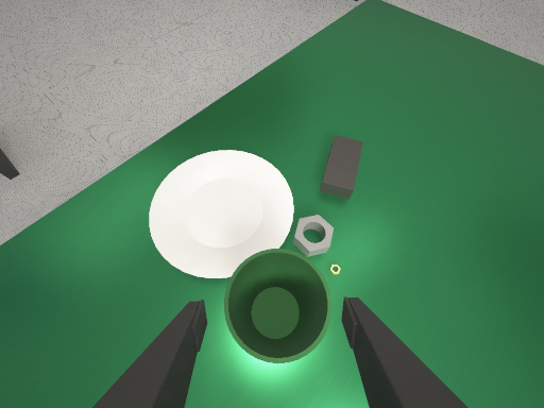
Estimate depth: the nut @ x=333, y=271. 271 millimeters
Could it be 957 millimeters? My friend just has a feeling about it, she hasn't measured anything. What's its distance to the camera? 271 millimeters
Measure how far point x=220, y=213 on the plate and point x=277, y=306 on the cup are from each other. 123 millimeters
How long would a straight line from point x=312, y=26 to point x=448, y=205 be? 2305 millimeters
